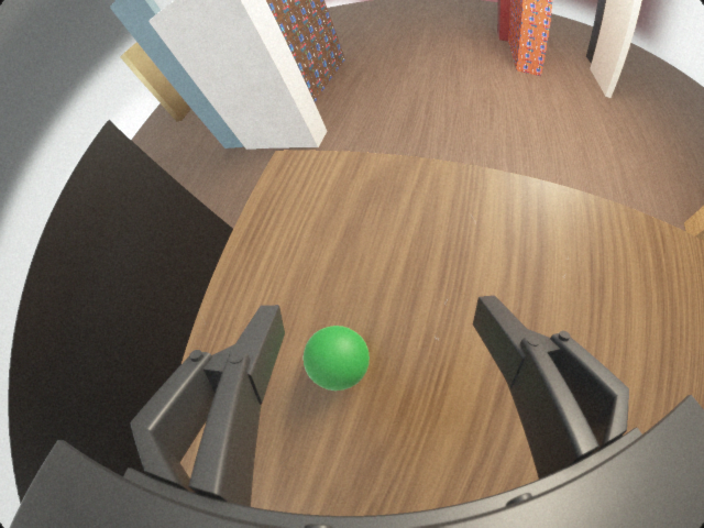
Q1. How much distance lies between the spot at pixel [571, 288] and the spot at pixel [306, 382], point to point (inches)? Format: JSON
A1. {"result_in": 8.5}

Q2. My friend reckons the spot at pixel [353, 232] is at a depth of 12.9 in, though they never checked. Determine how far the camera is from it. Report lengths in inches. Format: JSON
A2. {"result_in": 8.9}

